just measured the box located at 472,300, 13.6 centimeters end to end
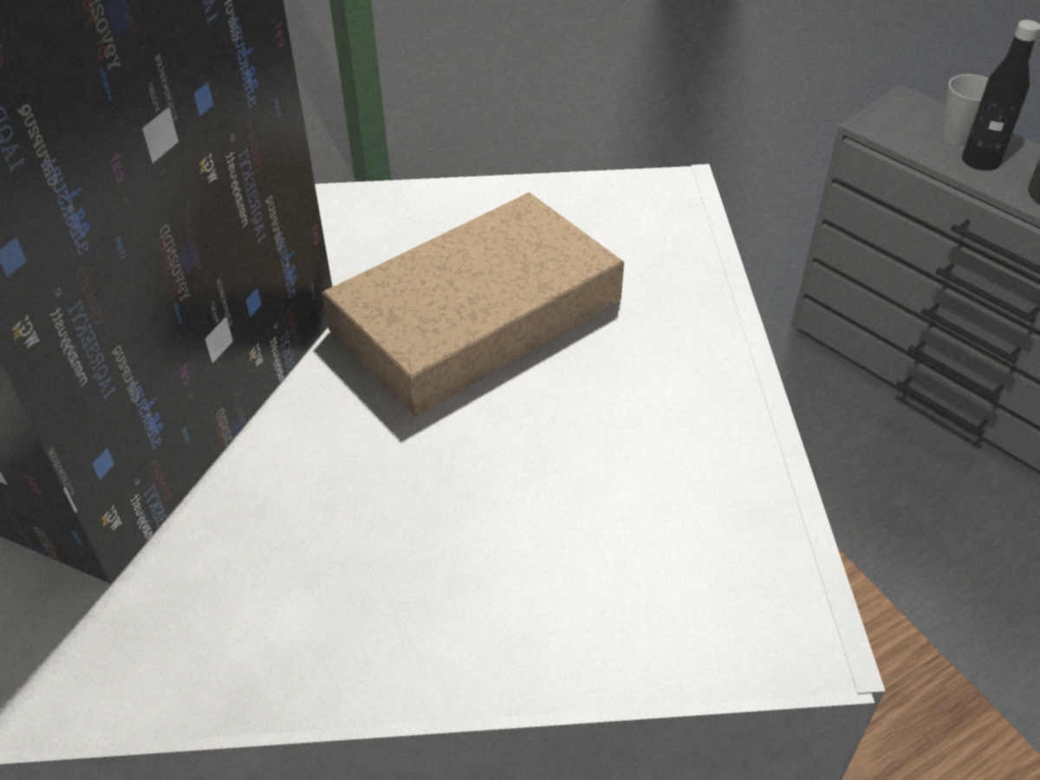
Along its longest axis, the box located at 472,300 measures 13.6 centimeters.
